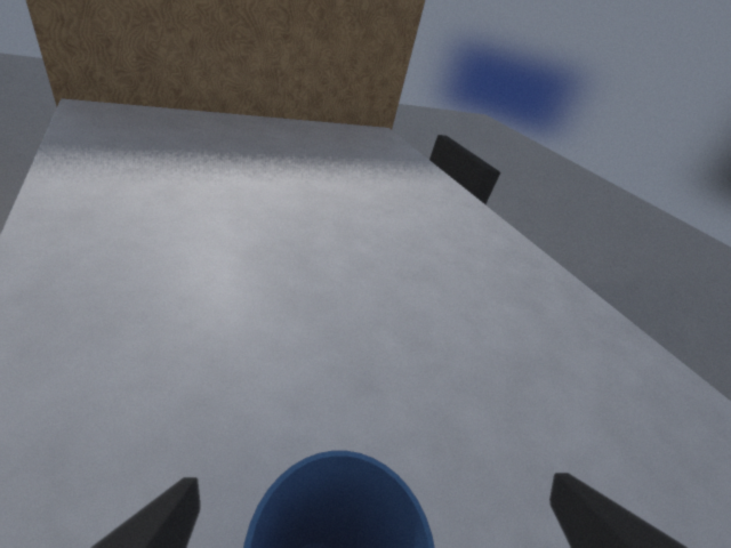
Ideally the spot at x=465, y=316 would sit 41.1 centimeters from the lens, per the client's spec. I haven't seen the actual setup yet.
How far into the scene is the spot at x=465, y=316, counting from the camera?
47.2 centimeters

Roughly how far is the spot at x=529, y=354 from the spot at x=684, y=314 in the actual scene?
246.7 centimeters

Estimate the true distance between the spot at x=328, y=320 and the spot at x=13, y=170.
232.2 centimeters

